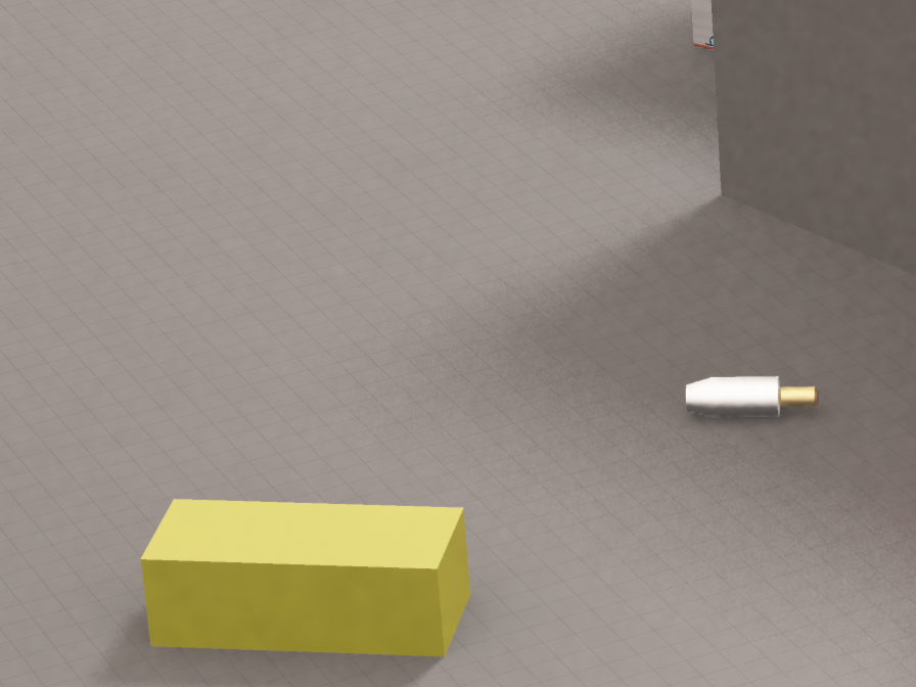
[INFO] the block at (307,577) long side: 8.5 cm
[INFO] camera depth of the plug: 128.1 cm
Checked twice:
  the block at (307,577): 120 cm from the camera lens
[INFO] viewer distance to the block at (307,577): 120 cm
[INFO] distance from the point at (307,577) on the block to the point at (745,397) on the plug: 16.9 cm
